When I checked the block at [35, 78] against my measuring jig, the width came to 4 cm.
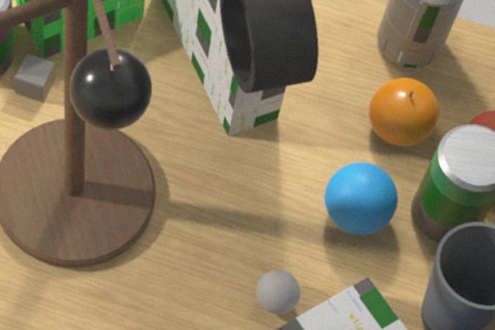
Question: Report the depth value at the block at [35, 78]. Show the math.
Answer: Real size = 4.0 cm (given)
Edges: (17, 72), (51, 83)
Apparent size = √((51 - 17)² + (83 - 72)²) = 36 px
Focal length ≈ 1430 px
Distance = focal length · real size / apparent size = 1430 · 4.0 / 36 = 158.9 cm
